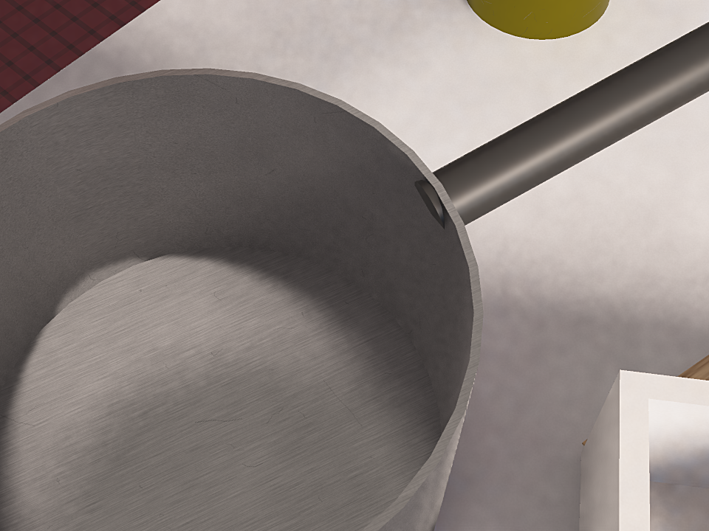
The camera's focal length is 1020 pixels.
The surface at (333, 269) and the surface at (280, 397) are 6.6 cm apart.
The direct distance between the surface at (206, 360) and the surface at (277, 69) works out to 17.4 cm.
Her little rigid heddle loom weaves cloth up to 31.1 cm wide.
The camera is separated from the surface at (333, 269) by 45.8 cm.
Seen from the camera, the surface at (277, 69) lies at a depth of 53.1 cm.
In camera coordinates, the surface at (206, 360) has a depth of 43.6 cm.
